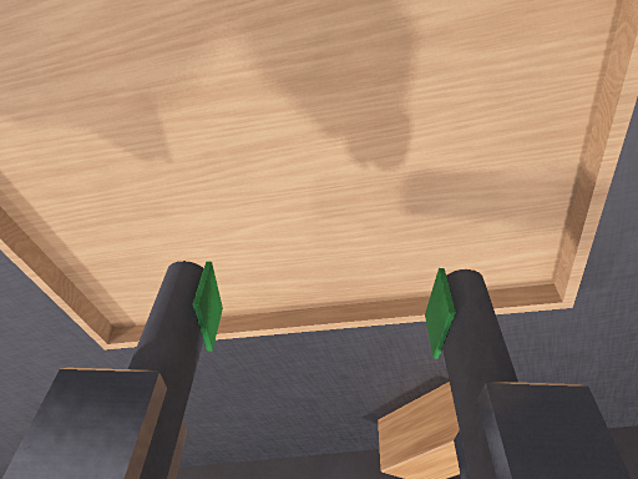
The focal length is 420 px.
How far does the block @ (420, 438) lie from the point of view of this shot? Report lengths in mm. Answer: about 292 mm
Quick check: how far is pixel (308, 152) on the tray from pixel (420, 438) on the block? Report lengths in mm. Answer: about 225 mm
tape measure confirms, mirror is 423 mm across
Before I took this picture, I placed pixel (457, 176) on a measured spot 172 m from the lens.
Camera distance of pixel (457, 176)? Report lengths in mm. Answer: I think there's been a mix-up: it looks like 172 mm, not 172 m.
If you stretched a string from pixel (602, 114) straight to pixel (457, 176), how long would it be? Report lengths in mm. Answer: about 52 mm
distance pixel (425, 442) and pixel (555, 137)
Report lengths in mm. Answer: about 218 mm
